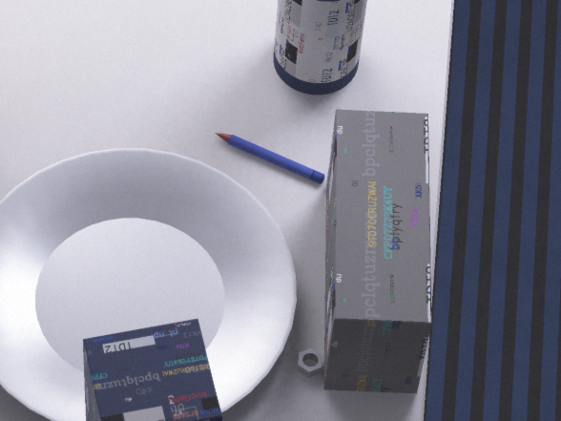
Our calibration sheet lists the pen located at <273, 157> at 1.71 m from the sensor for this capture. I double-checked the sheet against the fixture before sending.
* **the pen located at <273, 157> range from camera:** 1.71 m
